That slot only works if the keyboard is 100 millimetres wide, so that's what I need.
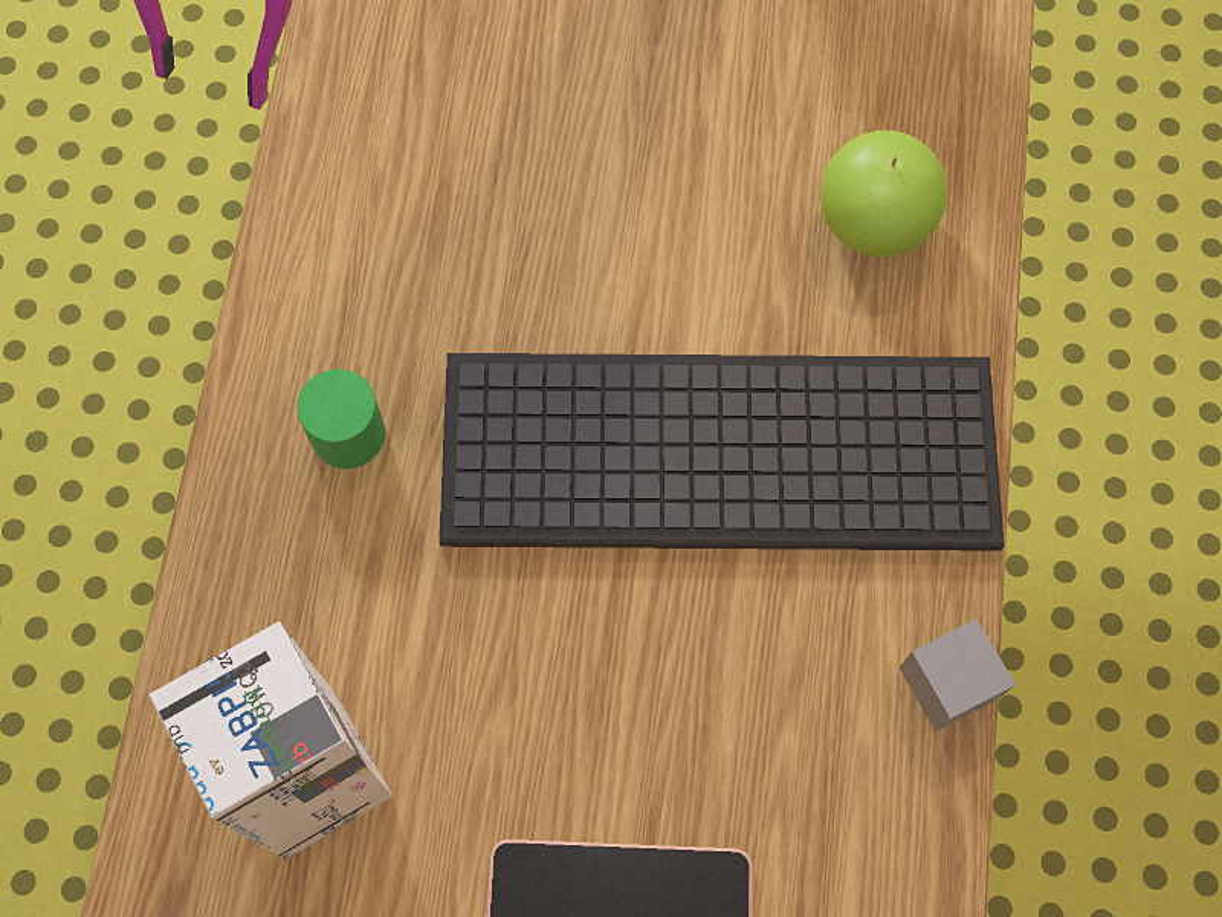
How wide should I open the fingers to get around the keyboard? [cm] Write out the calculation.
Distance ≈ 105.4 cm
Edge pixels: (720, 547), (722, 354)
Size in pixels = √((722 - 720)² + (547 - 354)²) = 193 px
Focal length ≈ 1640 px
True size = distance × size in pixels / focal length = 105.4 × 193 / 1640 = 12.4 cm
